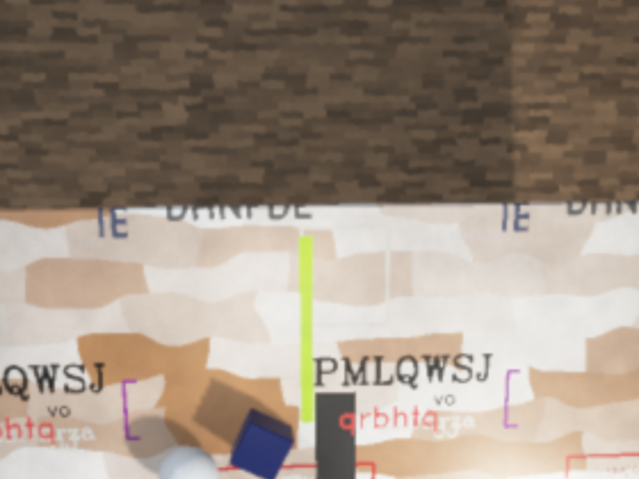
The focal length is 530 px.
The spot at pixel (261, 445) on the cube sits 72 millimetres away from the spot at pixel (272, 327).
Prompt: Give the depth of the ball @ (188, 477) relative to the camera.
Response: It's 277 millimetres away.

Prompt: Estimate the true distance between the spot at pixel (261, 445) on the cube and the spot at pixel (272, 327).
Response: You said it's 72 millimetres.

